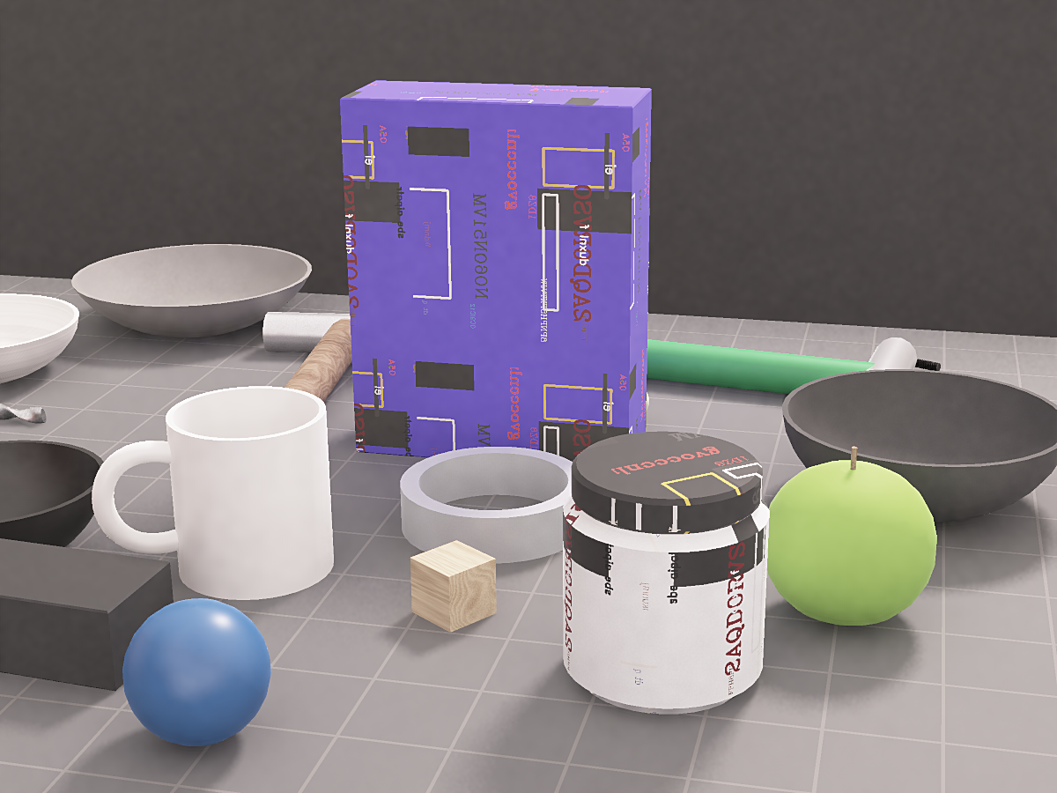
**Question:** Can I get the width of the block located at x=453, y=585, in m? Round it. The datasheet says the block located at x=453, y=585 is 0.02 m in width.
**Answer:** Based on your figure, 0.02 m.

